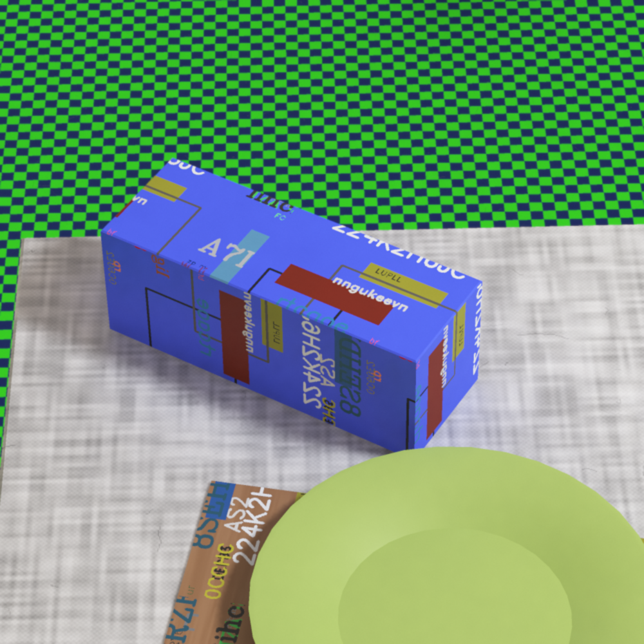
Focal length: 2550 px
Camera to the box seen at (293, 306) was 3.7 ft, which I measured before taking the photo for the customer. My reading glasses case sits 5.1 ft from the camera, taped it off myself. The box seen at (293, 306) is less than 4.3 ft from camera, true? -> yep
